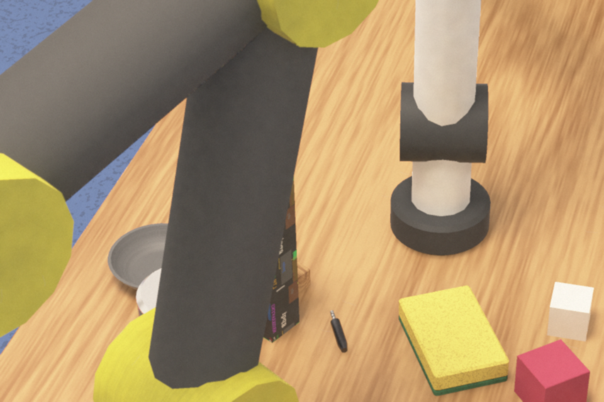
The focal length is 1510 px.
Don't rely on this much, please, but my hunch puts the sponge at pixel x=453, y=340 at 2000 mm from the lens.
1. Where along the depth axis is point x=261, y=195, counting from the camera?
972 mm
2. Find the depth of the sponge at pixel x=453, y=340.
1287 mm
